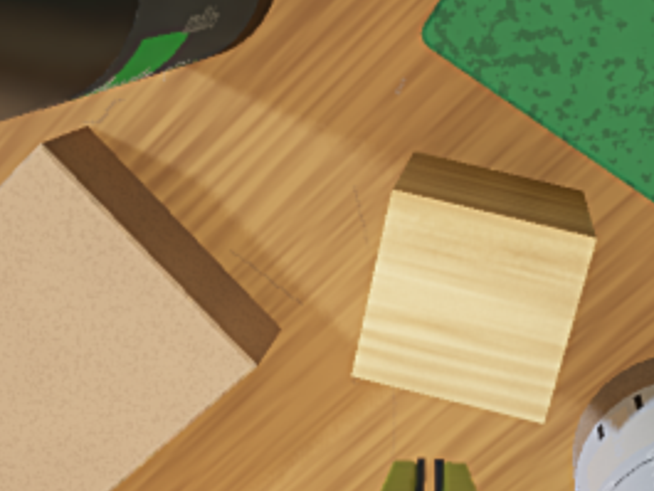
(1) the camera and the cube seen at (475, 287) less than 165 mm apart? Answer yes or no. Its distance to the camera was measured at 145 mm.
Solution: Yes
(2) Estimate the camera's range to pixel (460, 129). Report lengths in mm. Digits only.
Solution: 170
